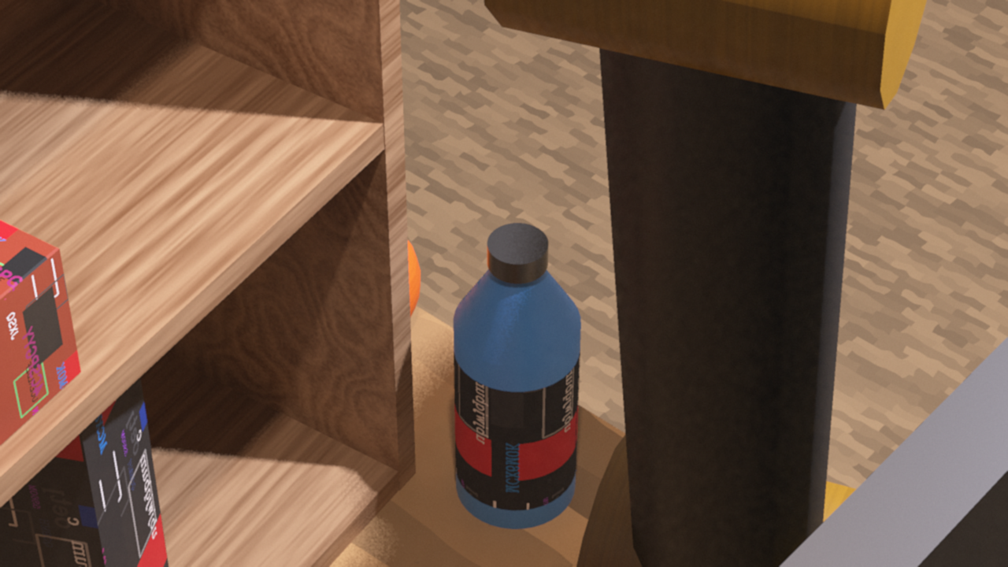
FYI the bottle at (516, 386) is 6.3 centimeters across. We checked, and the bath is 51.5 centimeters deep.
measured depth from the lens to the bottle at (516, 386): 114.8 centimeters
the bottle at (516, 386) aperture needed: 6.3 centimeters
